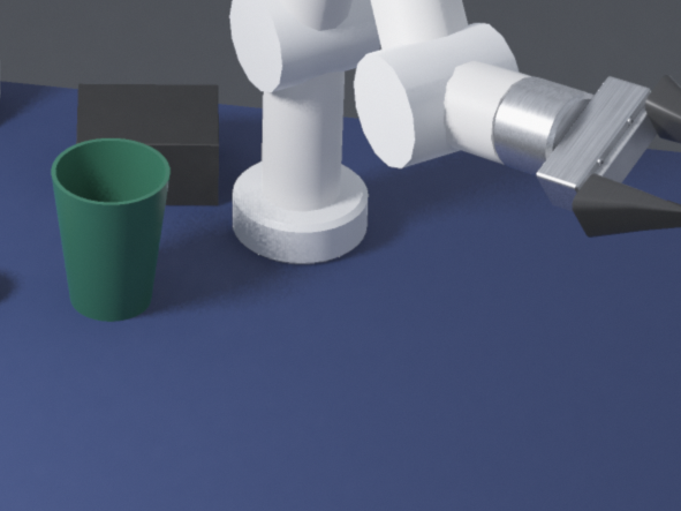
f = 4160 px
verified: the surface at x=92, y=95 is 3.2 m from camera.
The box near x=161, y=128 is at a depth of 3.17 m.
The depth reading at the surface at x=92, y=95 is 3.2 m.
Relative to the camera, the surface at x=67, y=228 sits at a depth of 3.02 m.
